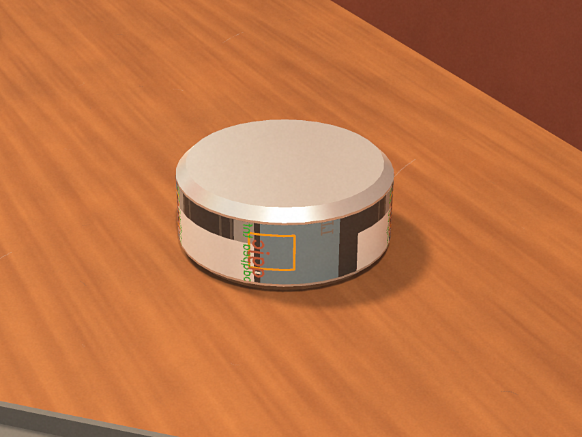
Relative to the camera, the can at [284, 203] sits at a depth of 41.9 centimetres.
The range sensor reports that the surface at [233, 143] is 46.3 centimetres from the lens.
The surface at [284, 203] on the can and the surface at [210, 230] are 3 centimetres apart.
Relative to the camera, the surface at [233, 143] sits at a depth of 46.3 centimetres.
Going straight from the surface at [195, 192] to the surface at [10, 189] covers 11.2 centimetres.
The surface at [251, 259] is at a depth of 42.4 centimetres.
